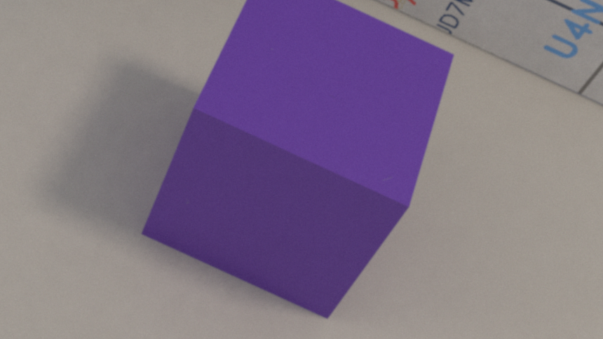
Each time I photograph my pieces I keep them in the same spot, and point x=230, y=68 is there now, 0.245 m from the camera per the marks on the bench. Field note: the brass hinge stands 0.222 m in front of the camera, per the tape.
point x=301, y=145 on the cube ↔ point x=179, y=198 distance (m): 0.035
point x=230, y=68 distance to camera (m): 0.245
